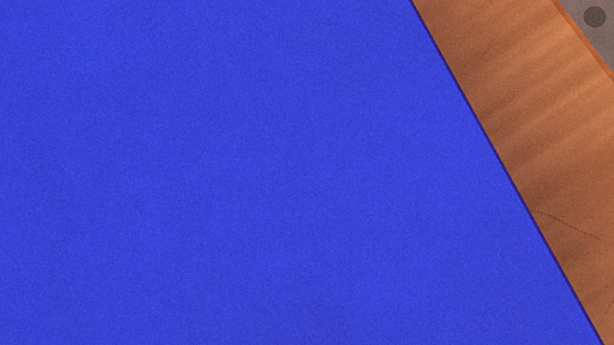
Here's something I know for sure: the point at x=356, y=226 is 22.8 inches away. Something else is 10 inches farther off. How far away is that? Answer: 32.8 inches
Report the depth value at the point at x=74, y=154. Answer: 22.8 inches
